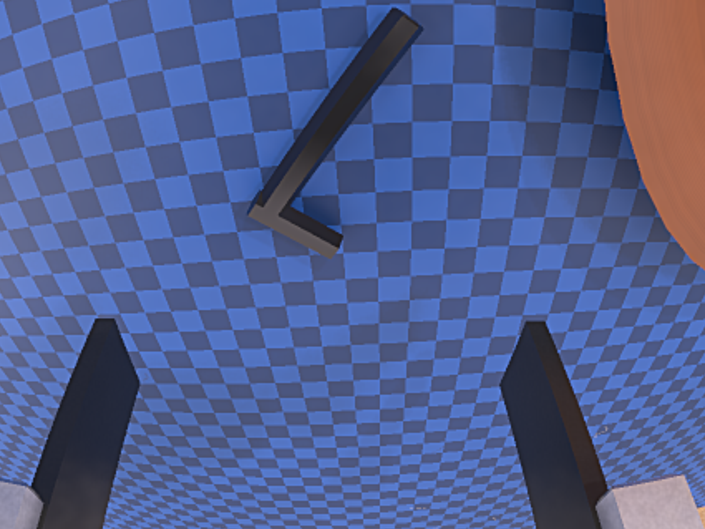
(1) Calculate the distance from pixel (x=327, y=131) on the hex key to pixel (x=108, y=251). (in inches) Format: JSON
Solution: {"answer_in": 2.6}
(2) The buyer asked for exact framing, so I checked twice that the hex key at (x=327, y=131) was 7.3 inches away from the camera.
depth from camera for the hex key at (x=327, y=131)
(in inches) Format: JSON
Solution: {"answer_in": 7.3}
